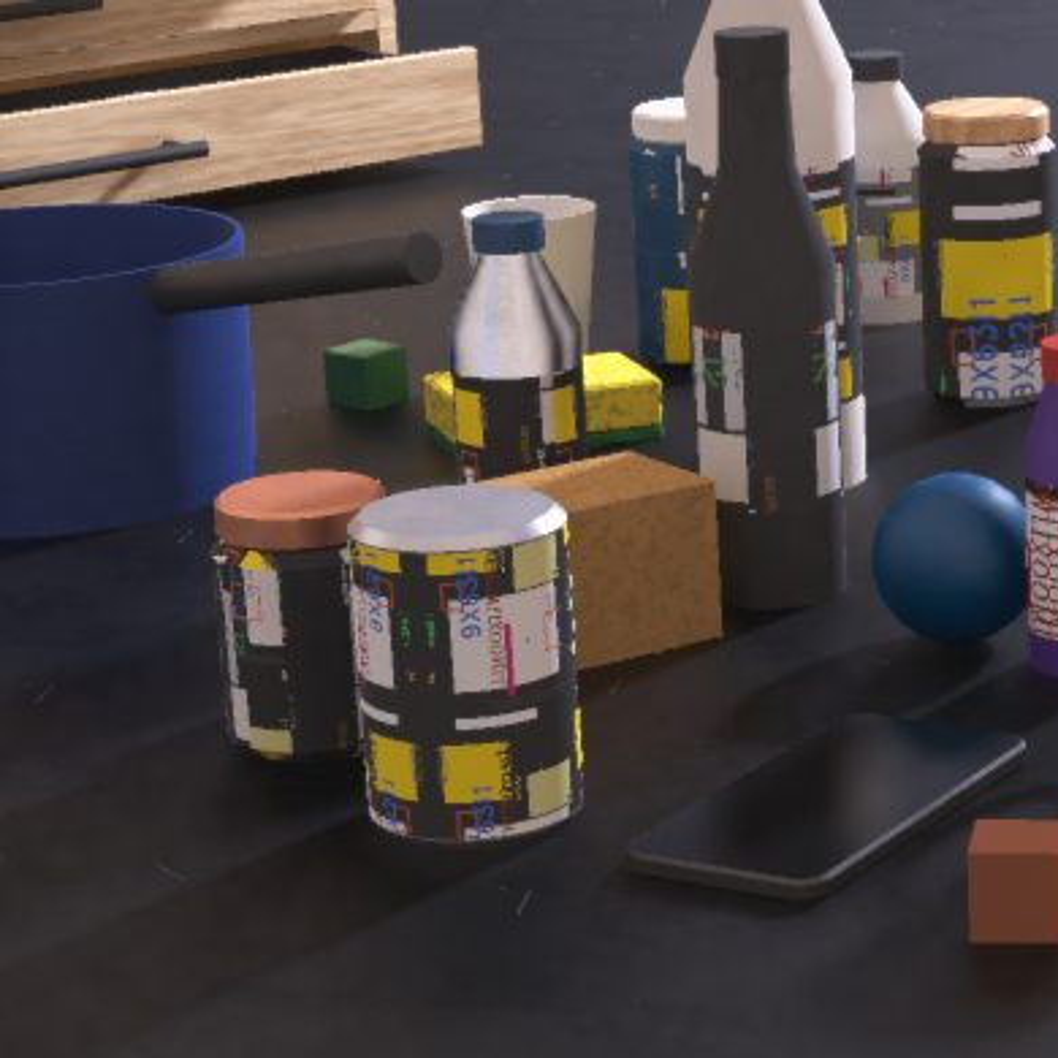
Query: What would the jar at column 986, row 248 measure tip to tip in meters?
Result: 0.15 m.
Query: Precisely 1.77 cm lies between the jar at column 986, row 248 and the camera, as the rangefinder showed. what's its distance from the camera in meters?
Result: It looks closer to 1.77 m, so I'd double-check that 1.77 cm.
